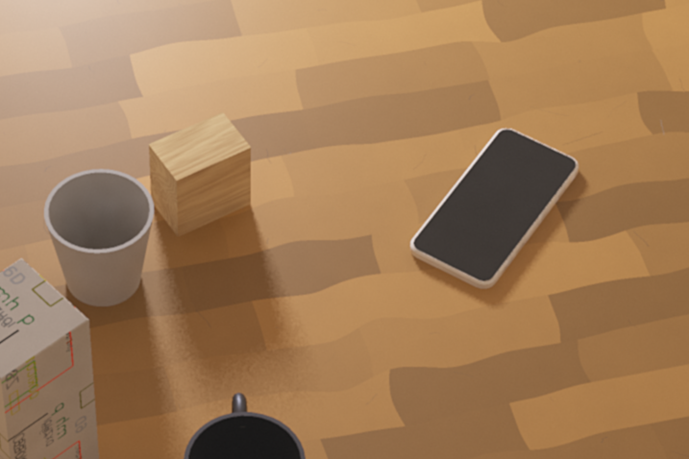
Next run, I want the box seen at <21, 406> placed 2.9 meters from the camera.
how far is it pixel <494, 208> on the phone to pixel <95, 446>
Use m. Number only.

0.4

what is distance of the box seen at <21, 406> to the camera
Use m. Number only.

1.65

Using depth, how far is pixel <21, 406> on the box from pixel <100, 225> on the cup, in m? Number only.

0.31

